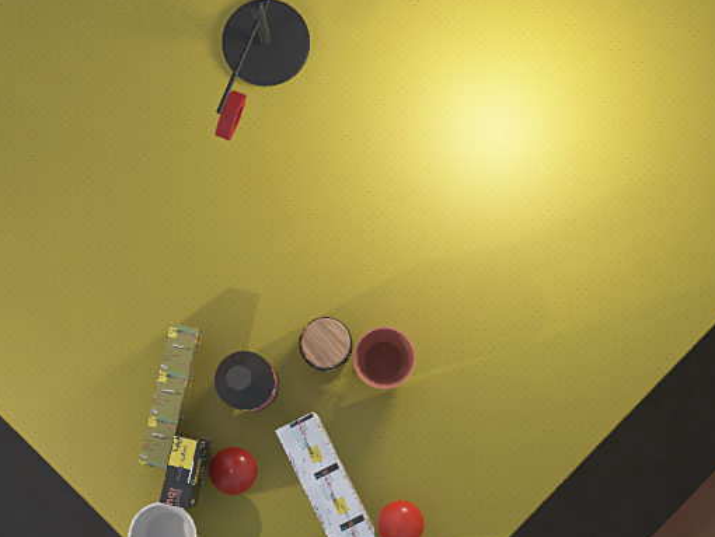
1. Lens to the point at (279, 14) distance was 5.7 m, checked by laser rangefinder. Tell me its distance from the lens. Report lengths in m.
5.7
